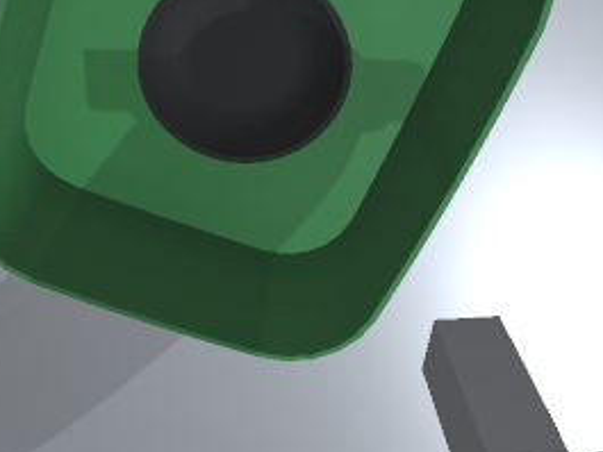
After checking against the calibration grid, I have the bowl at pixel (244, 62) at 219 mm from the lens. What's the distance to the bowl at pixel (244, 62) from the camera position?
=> 219 mm.
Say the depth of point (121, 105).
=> 229 mm.
